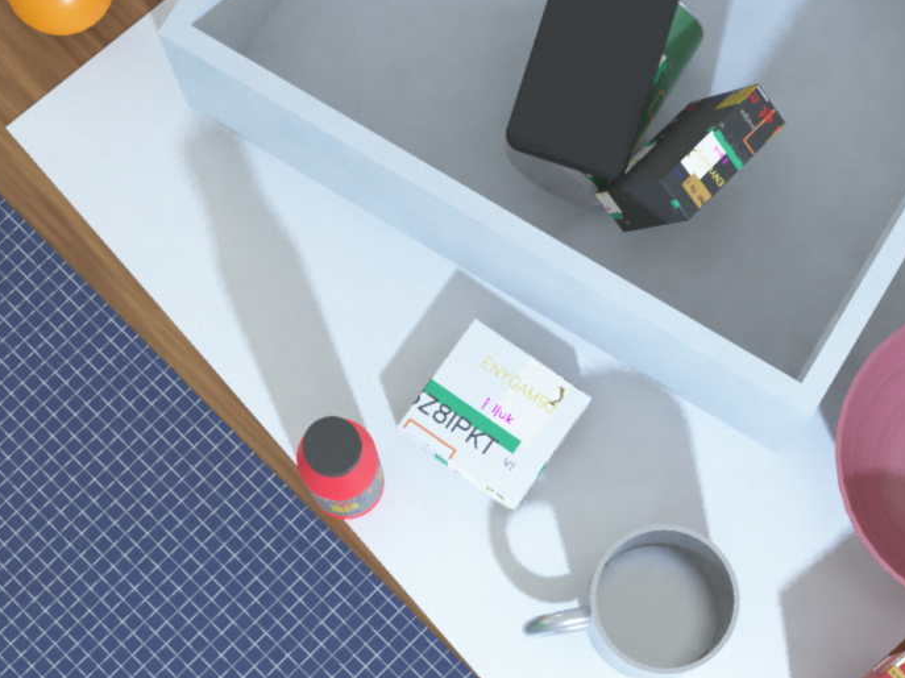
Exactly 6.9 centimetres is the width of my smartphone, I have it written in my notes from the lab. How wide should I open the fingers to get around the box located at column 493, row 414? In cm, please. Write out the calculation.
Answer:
Depth ≈ 116.1 cm
Opposite edges: (435, 373), (553, 455)
Size in the image = √((553 − 435)² + (455 − 373)²) = 144 px
Focal length ≈ 2080 px
True size = depth × size in the image ÷ focal length = 116.1 × 144 ÷ 2080 = 8.0 cm
